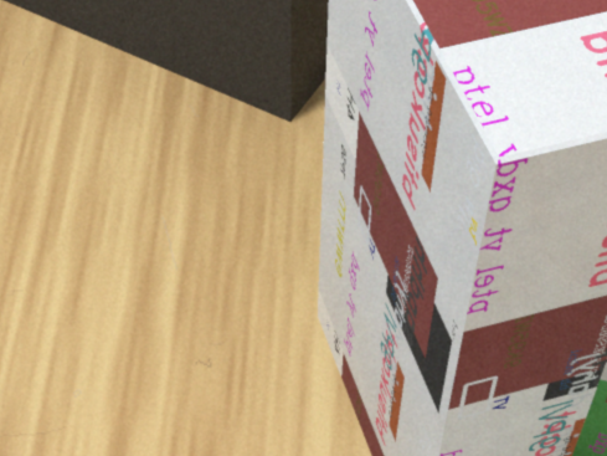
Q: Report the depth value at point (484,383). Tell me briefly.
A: Along the camera's viewing axis, point (484,383) is 28.3 cm out.
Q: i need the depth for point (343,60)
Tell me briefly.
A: The camera is separated from point (343,60) by 30.4 cm.
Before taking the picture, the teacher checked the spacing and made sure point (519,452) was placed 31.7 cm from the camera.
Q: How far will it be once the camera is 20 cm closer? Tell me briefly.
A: It works out to 11.7 cm.
